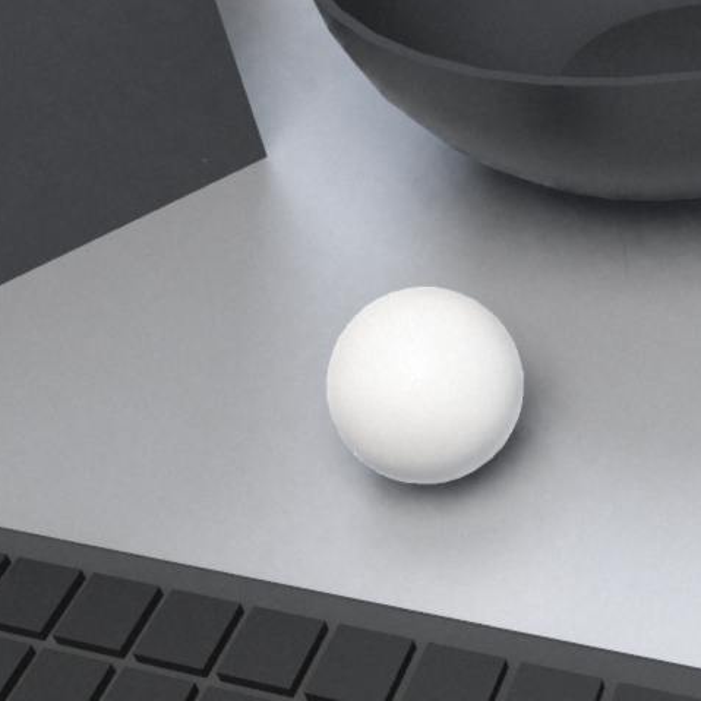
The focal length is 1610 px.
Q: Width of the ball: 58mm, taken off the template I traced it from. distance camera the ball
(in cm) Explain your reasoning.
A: Real size = 5.8 cm, as given
Opposite edges: (327, 385), (523, 385)
Size in the image = 523 - 327 = 196 px
Distance = focal length * real size / size in the image = 1610 * 5.8 / 196 = 47.6 cm
